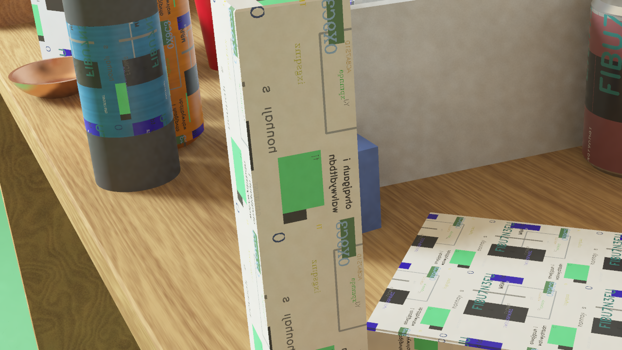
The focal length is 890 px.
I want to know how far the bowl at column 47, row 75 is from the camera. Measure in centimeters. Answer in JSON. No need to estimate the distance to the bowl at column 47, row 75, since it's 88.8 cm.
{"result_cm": 88.8}
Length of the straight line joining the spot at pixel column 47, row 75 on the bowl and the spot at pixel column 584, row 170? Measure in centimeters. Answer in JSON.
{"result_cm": 53.7}
